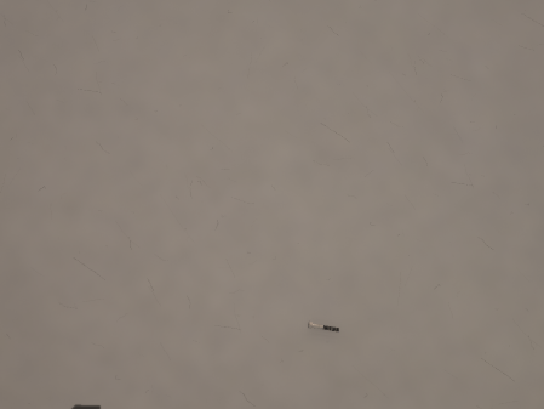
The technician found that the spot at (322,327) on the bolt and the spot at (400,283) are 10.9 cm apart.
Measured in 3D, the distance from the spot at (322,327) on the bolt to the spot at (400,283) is 10.9 cm.
